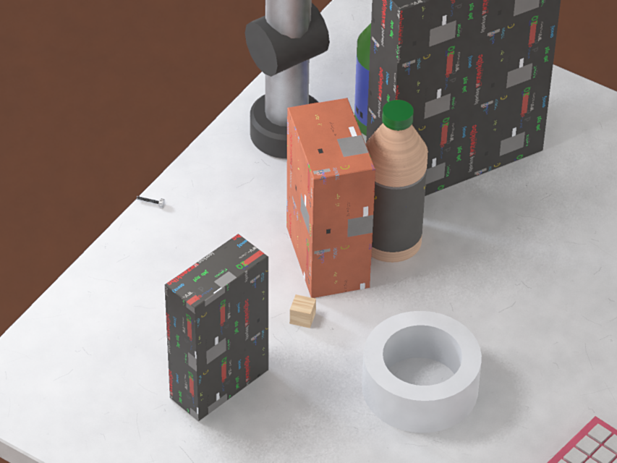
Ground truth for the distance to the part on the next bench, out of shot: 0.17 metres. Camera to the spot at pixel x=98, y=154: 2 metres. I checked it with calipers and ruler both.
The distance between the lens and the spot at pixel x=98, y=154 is 2 metres.
